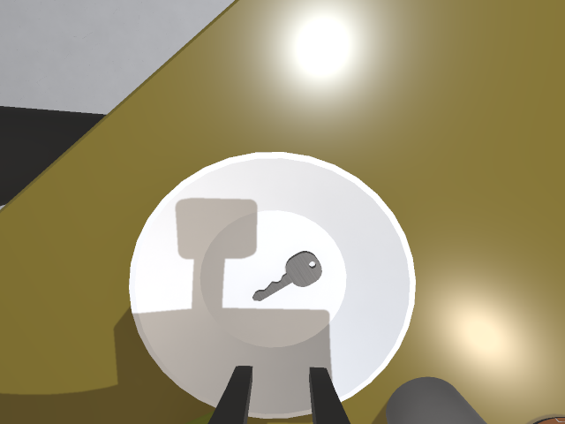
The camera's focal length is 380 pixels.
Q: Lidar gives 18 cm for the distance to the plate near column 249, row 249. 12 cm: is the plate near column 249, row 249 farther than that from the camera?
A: yes
